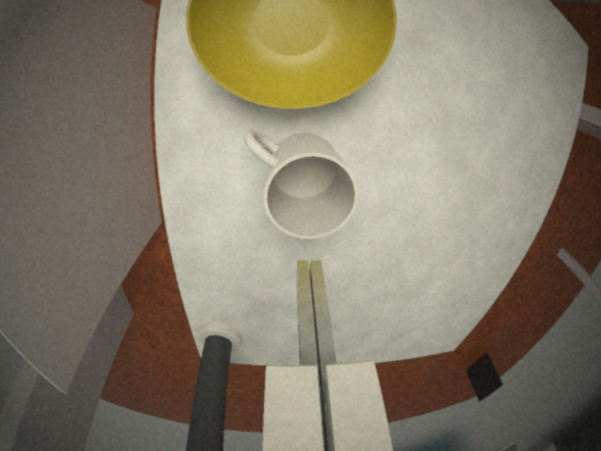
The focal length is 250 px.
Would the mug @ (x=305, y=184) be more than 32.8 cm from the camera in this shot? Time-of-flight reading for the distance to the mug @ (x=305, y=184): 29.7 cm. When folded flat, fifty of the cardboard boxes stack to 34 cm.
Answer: No
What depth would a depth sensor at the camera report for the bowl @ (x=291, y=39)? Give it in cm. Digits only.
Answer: 20.9
